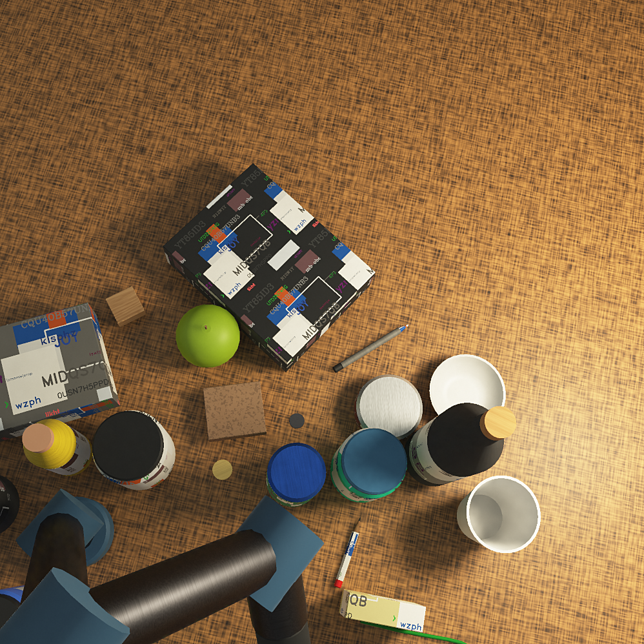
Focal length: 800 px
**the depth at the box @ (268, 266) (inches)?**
40.1 inches

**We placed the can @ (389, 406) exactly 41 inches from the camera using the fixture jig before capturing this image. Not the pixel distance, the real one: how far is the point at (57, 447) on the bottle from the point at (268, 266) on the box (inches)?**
13.7 inches

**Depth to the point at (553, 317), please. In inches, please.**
44.5 inches

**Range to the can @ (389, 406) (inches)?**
41 inches

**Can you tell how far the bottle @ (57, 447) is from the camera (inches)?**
35.3 inches

